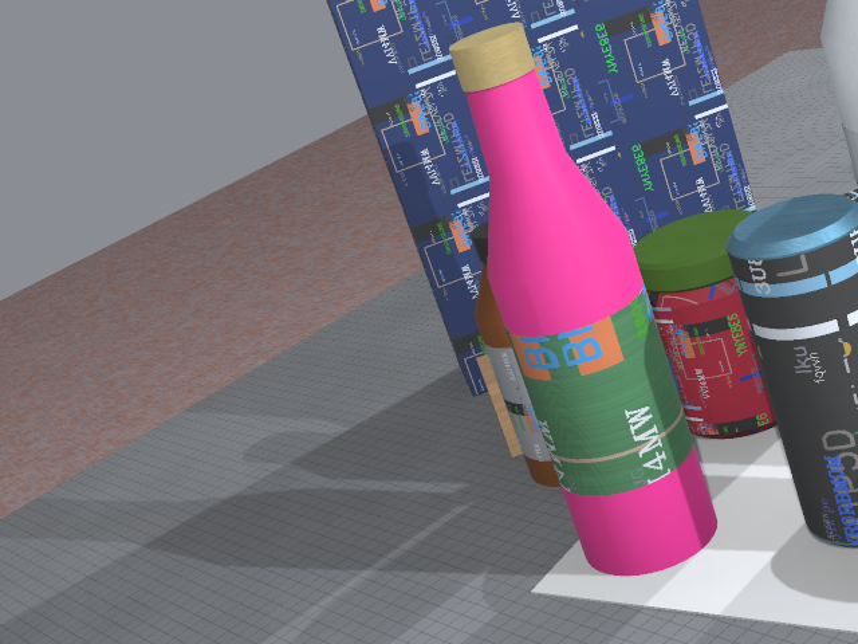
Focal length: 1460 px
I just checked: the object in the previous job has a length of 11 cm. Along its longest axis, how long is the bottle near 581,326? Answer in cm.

About 23.4 cm.

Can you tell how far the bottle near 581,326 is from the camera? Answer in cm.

About 57.7 cm.

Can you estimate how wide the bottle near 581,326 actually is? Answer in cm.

About 5.8 cm.

